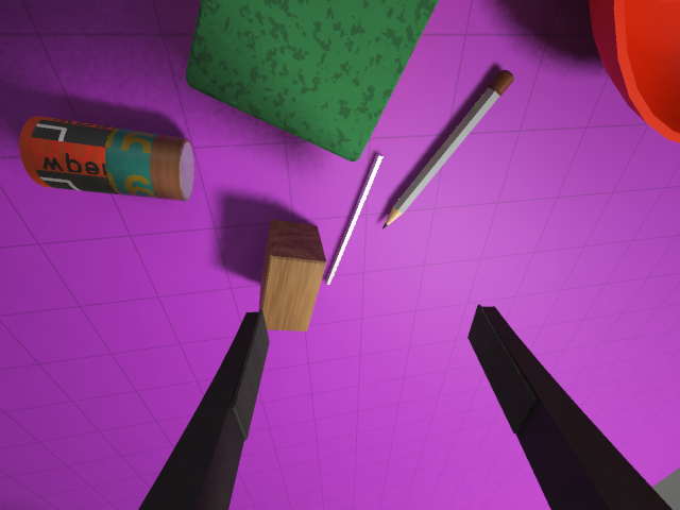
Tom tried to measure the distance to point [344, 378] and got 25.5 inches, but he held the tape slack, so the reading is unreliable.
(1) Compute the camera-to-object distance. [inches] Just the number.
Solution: 9.9
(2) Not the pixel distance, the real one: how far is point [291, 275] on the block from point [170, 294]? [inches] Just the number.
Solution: 3.4
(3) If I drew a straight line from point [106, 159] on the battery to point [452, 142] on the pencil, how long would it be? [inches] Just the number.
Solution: 5.8
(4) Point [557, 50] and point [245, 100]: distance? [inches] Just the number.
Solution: 5.8
